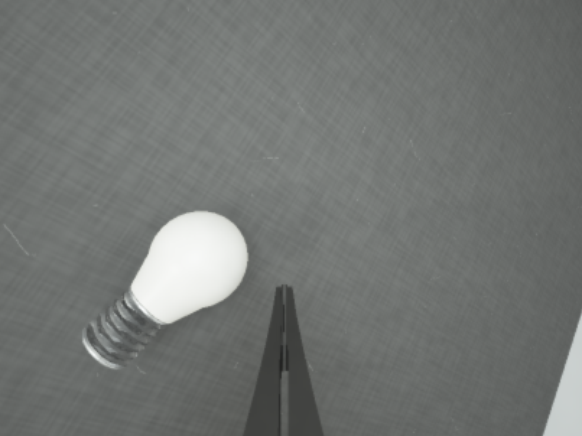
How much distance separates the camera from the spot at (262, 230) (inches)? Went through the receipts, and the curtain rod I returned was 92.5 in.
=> 7.2
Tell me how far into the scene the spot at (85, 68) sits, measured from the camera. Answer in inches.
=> 5.4
